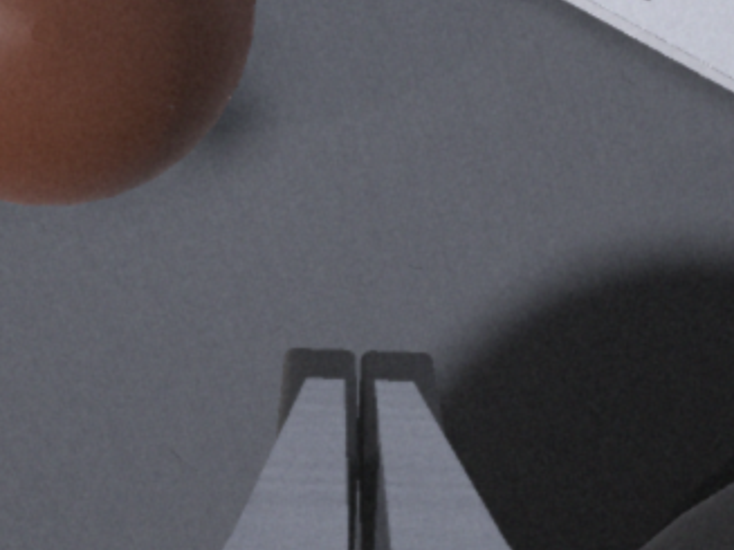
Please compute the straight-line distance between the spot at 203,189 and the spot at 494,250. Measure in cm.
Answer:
6.4 cm
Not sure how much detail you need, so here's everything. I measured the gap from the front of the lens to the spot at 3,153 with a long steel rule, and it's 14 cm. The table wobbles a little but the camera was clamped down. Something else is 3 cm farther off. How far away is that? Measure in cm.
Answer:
17 cm
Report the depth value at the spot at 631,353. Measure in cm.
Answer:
25.1 cm
